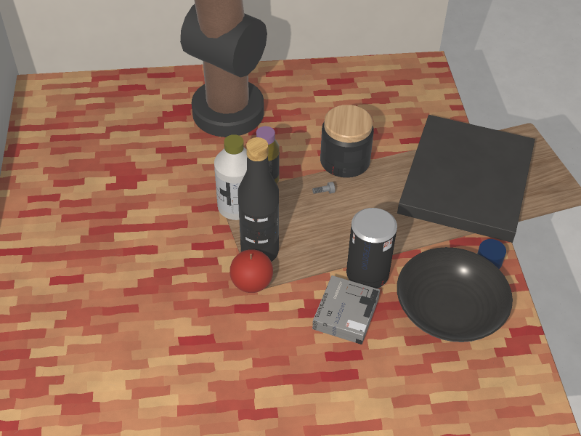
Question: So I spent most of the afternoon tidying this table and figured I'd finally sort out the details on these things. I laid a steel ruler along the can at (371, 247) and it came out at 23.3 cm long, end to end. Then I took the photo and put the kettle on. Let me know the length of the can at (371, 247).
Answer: 23.3 cm

